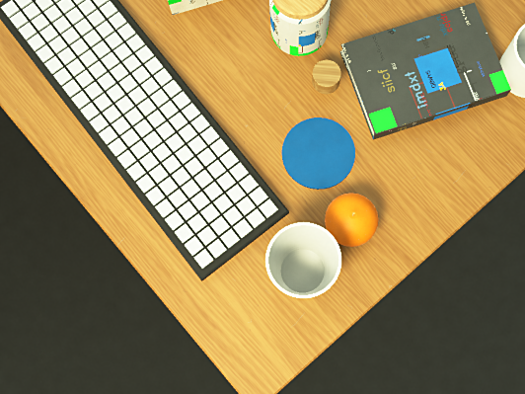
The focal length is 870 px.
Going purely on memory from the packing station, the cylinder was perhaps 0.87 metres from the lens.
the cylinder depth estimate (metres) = 1.054
